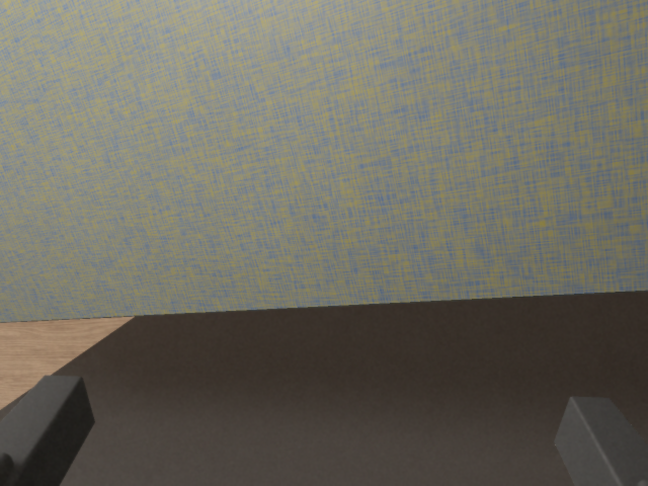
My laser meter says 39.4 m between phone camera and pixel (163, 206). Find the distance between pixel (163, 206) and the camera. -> 39.4 m can't be right. It looks like about 39.4 centimeters.
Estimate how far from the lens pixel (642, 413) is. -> The camera is 56.8 centimeters from pixel (642, 413).
